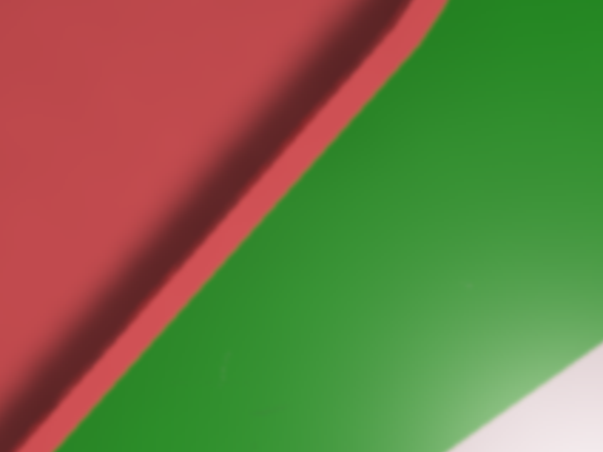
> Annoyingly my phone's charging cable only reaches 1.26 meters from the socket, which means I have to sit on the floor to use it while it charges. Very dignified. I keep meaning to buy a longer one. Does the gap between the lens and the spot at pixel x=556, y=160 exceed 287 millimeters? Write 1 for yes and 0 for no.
0
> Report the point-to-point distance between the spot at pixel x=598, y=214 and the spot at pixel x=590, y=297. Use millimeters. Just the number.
22
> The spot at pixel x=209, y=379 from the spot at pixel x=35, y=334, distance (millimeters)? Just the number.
47
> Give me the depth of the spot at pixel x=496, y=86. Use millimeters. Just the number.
230
